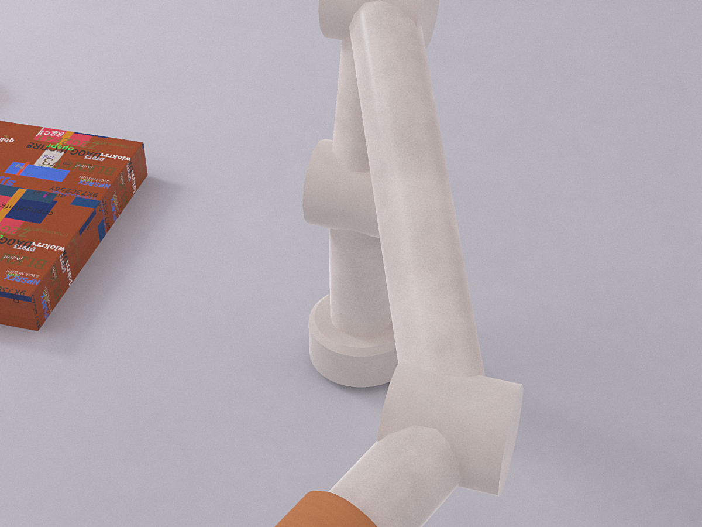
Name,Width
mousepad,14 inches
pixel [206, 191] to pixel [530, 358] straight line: 11.9 inches.
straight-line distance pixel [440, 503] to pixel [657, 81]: 25.9 inches.
